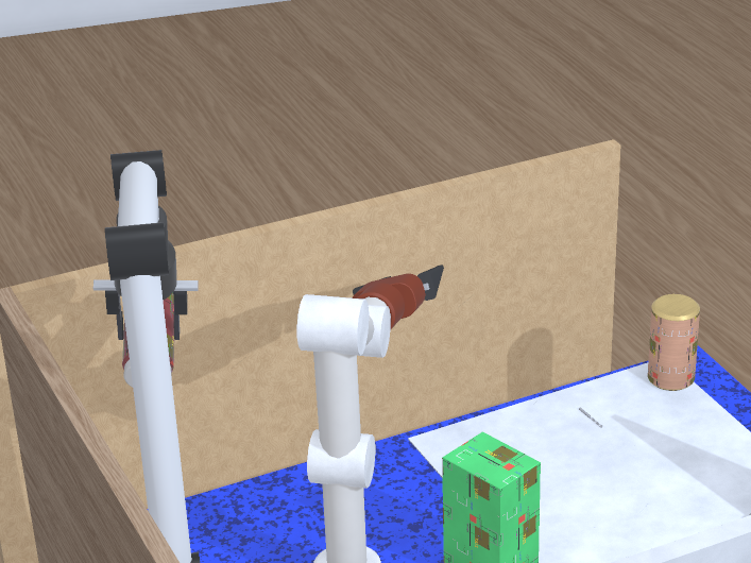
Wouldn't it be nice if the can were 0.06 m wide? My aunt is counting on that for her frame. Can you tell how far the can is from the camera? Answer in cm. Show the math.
Real size ≈ 6.4 cm
Opposite edges: (650, 340), (697, 344)
Apparent size = √((697 − 650)² + (344 − 340)²) = 47 px
Focal length ≈ 1950 px
Distance from the camera = focal length × real size / apparent size = 1950 × 6.4 / 47 = 265.5 cm
